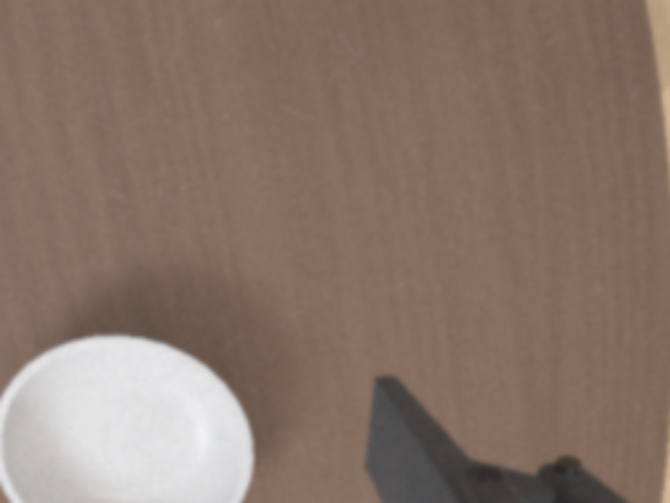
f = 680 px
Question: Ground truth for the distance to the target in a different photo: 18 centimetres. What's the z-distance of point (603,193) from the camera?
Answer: 25.3 centimetres.

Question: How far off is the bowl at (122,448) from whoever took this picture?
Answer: 23 centimetres.

